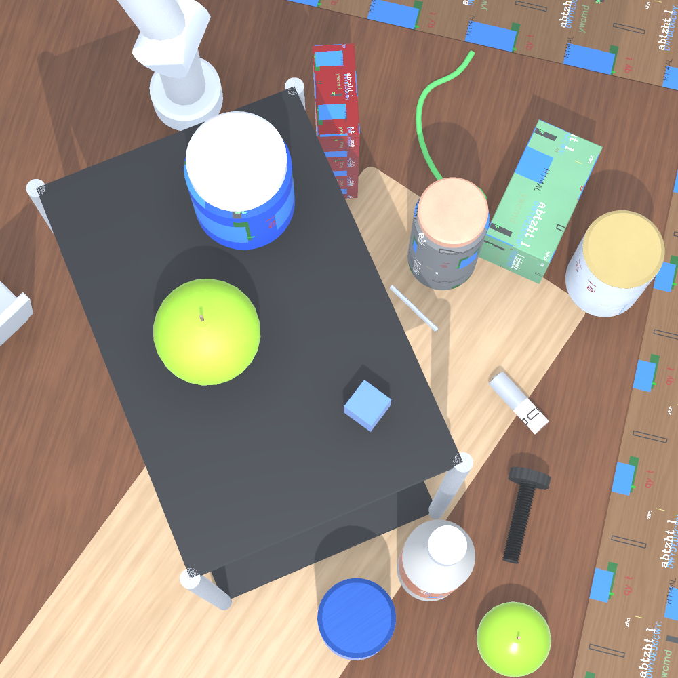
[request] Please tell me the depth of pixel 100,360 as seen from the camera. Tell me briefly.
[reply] The distance from the camera to pixel 100,360 is 135.8 cm.
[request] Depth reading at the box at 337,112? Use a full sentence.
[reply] The z-distance from the camera to the box at 337,112 is 123.6 cm.
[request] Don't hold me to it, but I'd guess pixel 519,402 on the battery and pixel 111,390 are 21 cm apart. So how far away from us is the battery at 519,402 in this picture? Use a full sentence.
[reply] The battery at 519,402 has a depth from the camera of 132.9 cm.
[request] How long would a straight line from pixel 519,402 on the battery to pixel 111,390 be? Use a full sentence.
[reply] As the crow flies, pixel 519,402 on the battery to pixel 111,390 is 38.8 cm.
